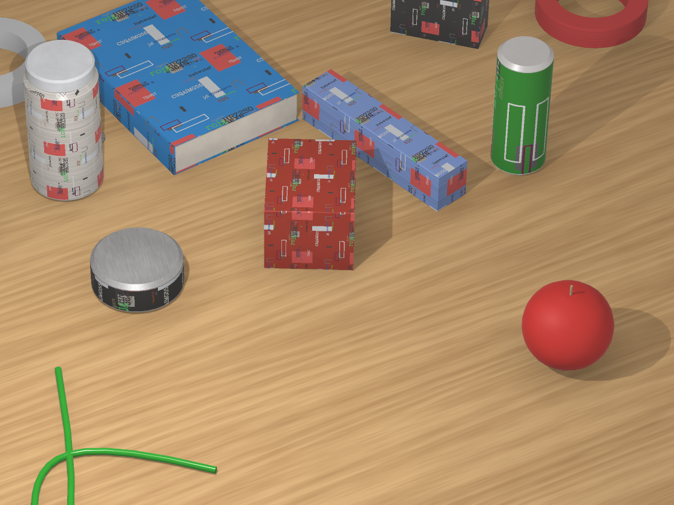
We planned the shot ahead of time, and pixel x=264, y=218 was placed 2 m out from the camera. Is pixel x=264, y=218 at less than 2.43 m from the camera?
Yes

